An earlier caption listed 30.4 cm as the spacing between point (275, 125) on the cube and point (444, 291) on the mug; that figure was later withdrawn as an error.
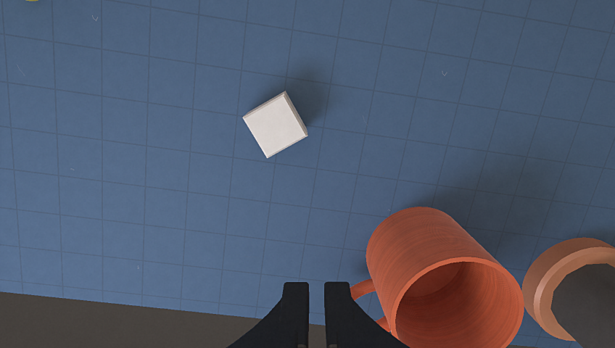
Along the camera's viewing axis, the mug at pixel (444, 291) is 30.9 cm out.
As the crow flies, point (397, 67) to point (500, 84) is 7.9 cm.
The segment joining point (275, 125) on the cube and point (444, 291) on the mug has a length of 20 cm.
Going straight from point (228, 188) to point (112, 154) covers 9 cm.
